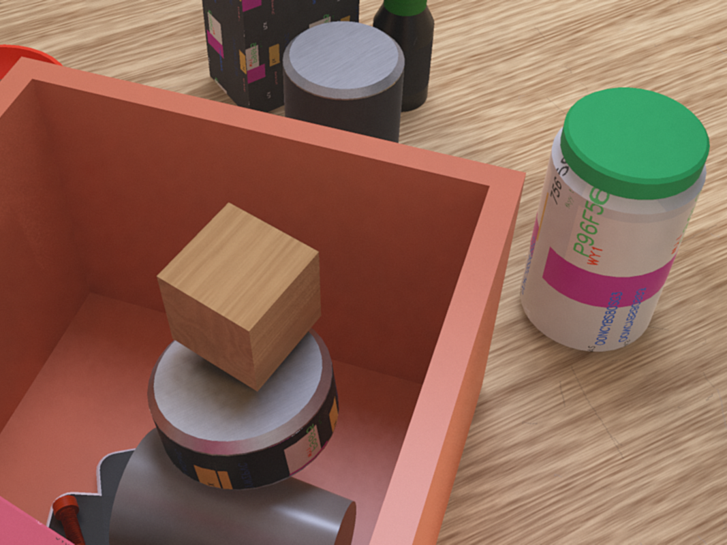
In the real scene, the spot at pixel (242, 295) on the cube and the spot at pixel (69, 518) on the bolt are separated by 175 millimetres, point to point.
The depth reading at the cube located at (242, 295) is 424 millimetres.
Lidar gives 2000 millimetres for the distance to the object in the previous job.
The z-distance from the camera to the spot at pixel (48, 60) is 724 millimetres.
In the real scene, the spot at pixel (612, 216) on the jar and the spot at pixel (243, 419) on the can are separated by 218 millimetres, point to point.
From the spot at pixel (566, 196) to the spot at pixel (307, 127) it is 145 millimetres.
